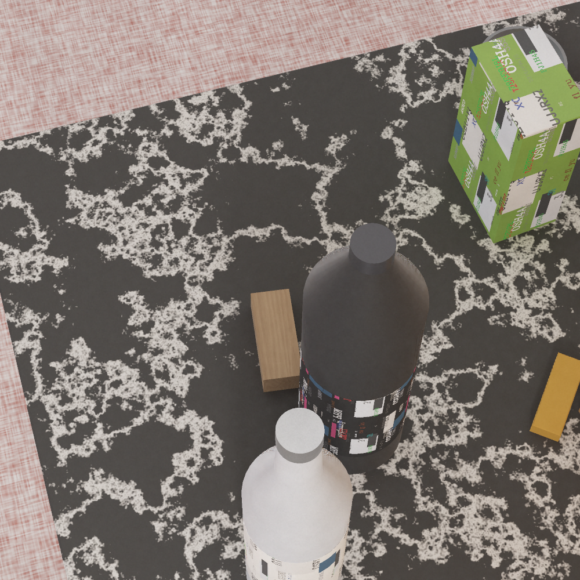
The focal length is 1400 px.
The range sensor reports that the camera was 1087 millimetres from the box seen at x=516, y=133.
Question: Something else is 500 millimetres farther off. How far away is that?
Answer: 1587 millimetres

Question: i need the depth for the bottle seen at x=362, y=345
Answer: ~921 millimetres

